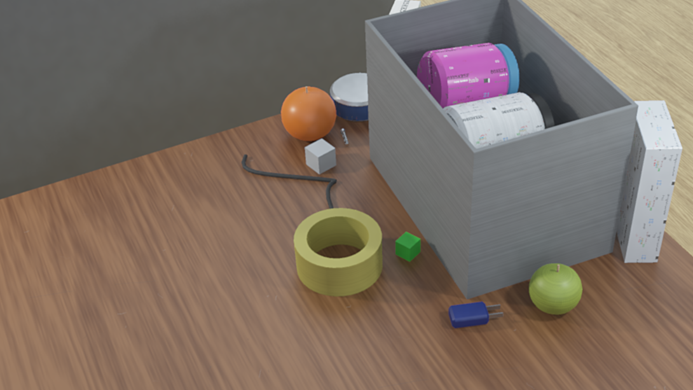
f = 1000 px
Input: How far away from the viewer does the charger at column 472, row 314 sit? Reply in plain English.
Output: The distance between the lens and the charger at column 472, row 314 is 114.5 cm.
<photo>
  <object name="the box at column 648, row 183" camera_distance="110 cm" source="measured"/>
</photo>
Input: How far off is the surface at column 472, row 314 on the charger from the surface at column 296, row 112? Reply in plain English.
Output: As the crow flies, the surface at column 472, row 314 on the charger to the surface at column 296, row 112 is 39.9 cm.
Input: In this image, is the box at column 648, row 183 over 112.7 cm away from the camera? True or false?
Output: False.
